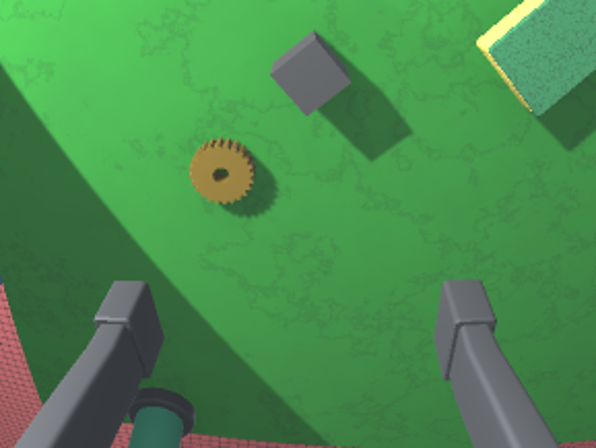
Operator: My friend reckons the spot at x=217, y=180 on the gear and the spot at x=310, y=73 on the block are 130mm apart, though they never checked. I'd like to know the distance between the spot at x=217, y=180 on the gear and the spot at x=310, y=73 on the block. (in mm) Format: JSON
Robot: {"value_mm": 127}
